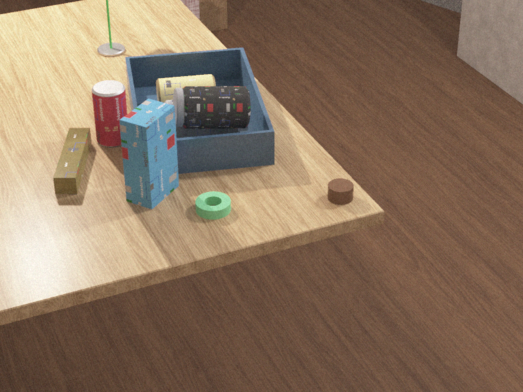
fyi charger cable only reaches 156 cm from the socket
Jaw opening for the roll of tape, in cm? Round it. 6 cm
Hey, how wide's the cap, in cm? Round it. 5 cm
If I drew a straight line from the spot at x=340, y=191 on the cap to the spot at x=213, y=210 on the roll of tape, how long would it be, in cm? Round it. 24 cm
